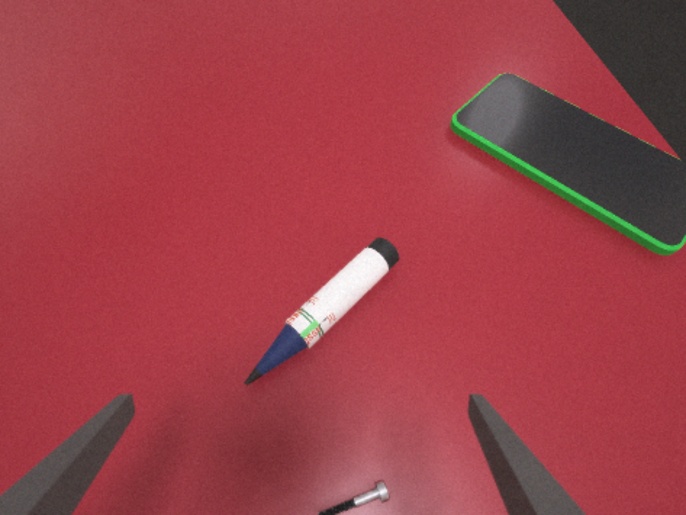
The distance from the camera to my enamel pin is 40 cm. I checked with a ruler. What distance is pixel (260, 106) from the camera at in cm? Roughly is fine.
It's 28 cm away.

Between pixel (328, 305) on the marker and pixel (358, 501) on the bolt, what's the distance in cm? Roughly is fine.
About 8 cm, straight-line.

